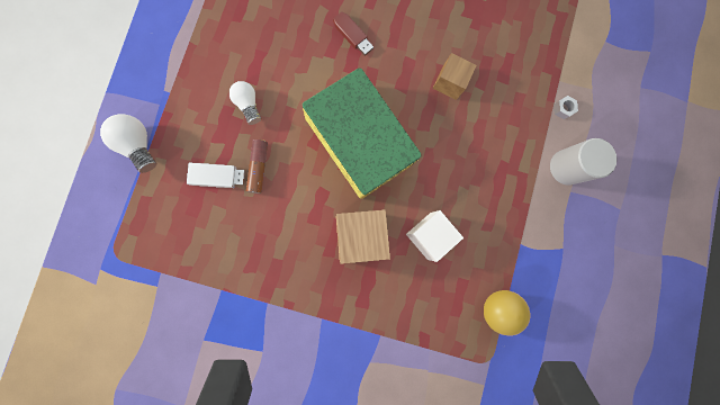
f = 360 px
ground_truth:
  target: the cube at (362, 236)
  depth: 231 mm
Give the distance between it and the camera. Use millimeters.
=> 231 mm
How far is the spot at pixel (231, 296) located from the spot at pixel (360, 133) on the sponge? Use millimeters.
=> 143 mm
